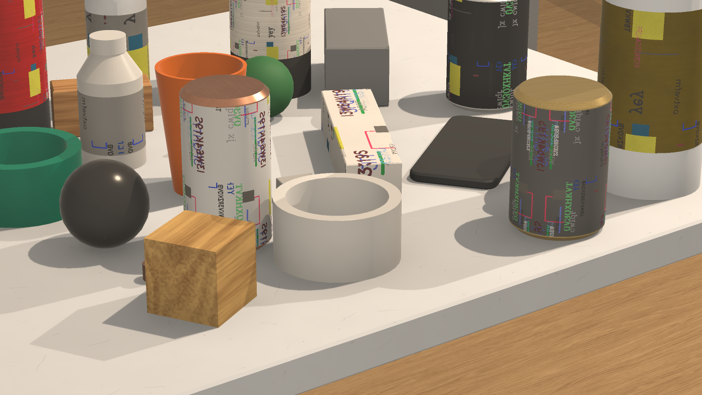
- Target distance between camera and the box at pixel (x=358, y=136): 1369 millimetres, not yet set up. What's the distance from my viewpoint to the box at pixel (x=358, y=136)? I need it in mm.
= 1422
